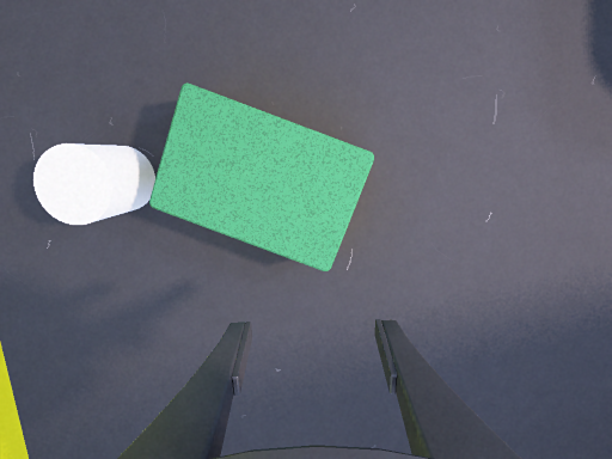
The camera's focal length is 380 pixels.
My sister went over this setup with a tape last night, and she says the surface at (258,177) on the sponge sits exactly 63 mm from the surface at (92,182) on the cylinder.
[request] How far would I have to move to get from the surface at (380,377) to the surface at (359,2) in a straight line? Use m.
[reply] 0.175 m
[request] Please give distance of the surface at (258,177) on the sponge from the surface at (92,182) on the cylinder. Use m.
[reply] 0.063 m
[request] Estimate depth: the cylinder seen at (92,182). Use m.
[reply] 0.146 m
